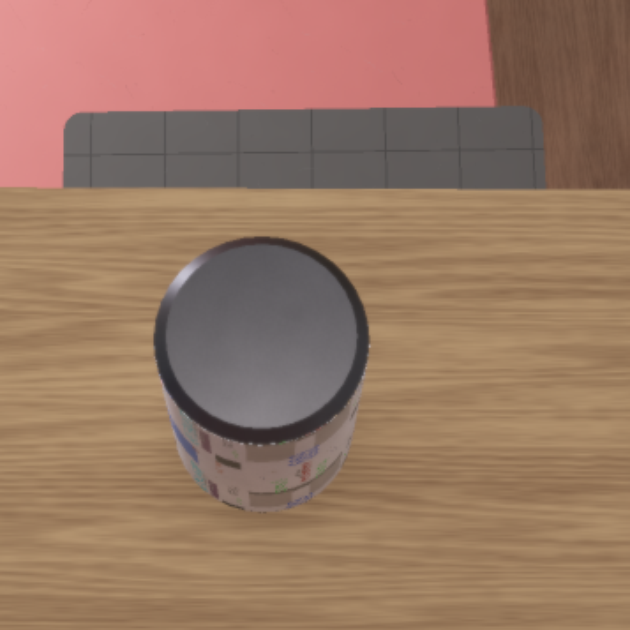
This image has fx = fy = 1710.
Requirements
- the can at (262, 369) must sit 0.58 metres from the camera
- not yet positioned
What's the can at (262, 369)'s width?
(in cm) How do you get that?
Depth ≈ 51.7 cm
Endpoints: (165, 398), (367, 348)
Apparent size = √((367 - 165)² + (398 - 348)²) = 208 px
Physical size = depth × apparent size / focal length = 51.7 × 208 / 1710 = 6.3 cm
